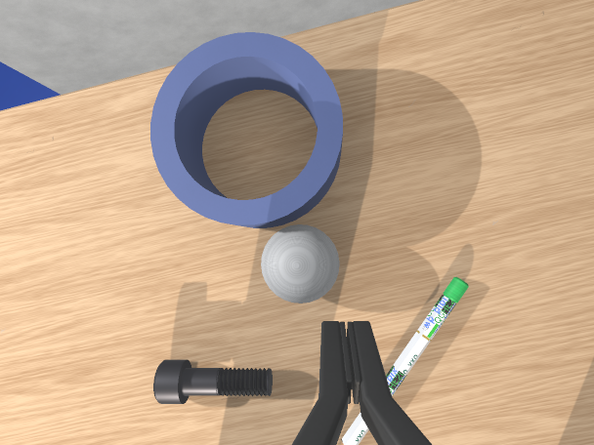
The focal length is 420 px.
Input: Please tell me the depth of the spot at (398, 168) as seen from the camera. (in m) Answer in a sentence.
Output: The spot at (398, 168) sits 0.258 m from the camera.
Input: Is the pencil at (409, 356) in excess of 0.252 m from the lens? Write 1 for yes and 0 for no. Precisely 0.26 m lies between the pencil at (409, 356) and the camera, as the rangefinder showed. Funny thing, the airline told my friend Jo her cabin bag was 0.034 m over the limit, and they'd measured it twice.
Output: 1
